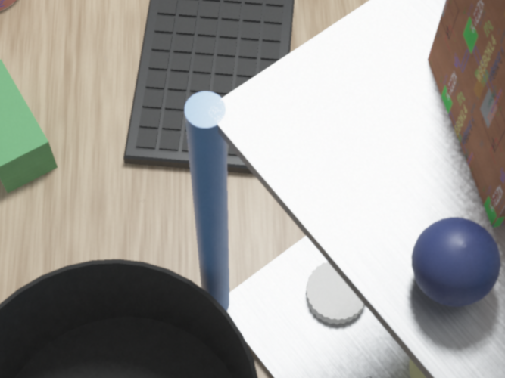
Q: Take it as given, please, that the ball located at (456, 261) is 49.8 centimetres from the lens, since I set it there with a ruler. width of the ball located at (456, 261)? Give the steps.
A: Depth = 49.8 cm (as stated)
Endpoints: (411, 261), (500, 261)
Size in the image = 500 − 411 = 89 px
Focal length ≈ 1030 px
True size = depth × size in the image ÷ focal length = 49.8 × 89 ÷ 1030 = 4.3 cm
